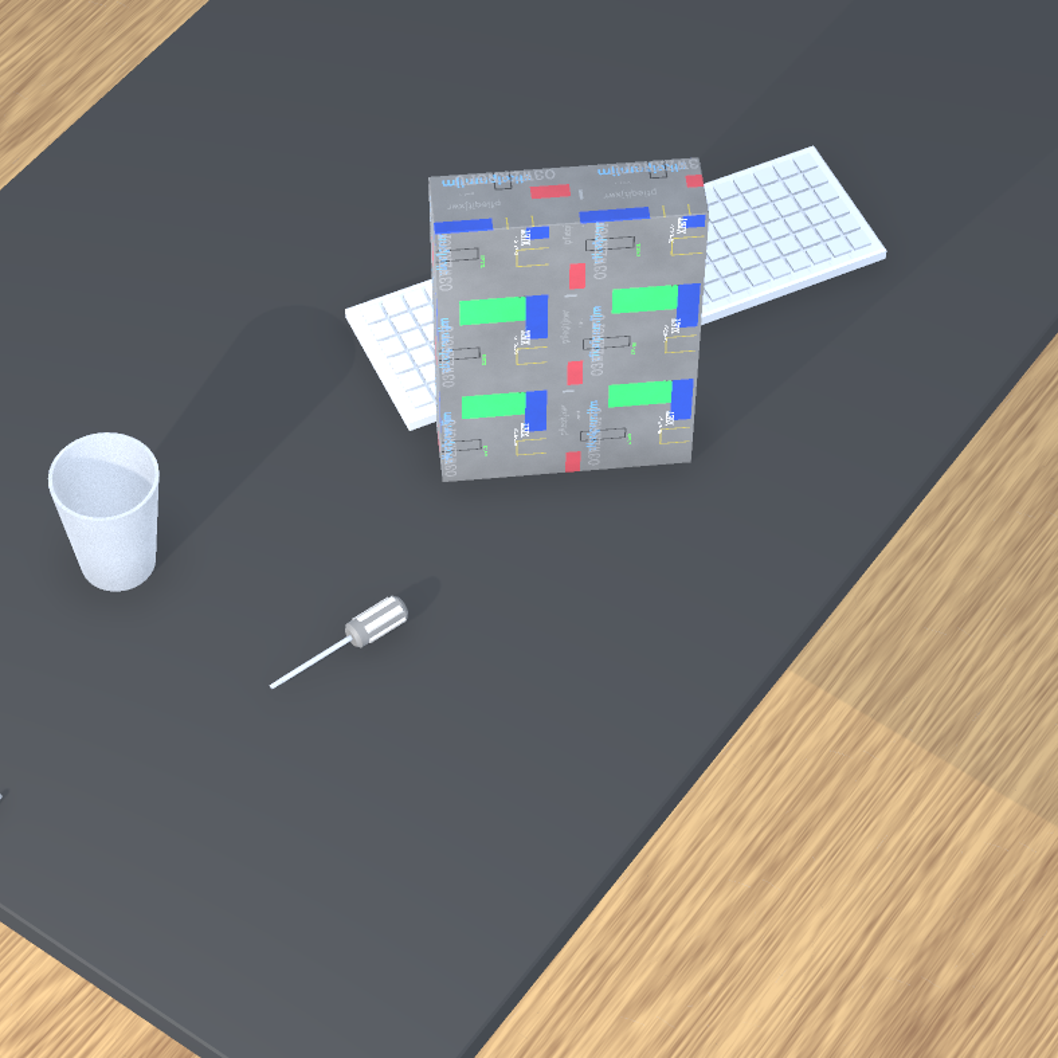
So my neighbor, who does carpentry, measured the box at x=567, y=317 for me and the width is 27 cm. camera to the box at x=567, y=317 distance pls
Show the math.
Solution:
Actual span = 27.0 cm (as stated)
Edges: (433, 329), (701, 310)
Apparent span = √((701 − 433)² + (329 − 310)²) = 269 px
Focal length ≈ 3200 px
Distance from the camera = focal length × actual span ÷ apparent span = 3200 × 27.0 ÷ 269 = 321.2 cm
